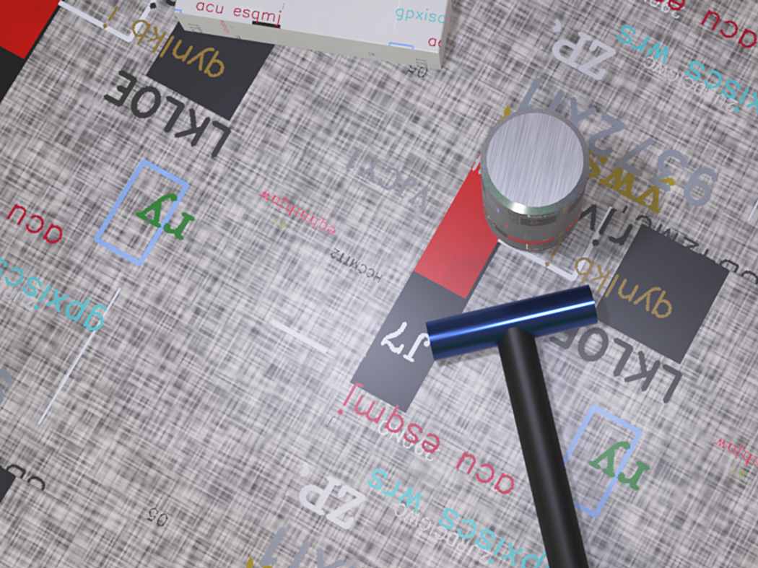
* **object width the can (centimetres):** 6.3
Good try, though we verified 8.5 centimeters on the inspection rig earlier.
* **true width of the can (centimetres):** 8.5
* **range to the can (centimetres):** 128.1
